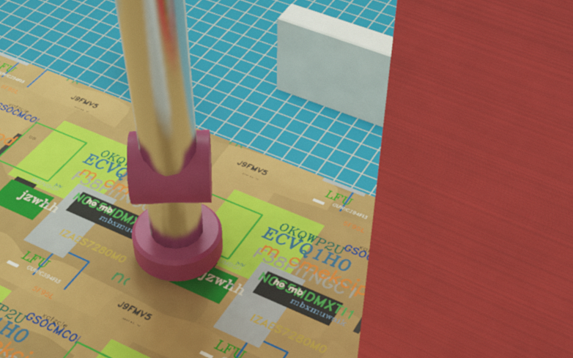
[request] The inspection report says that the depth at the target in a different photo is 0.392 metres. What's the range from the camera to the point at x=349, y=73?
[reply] ~2.652 metres
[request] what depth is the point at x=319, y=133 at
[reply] ~2.699 metres
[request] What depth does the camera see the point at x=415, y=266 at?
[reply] ~0.693 metres
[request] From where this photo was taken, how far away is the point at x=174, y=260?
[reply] ~1.101 metres
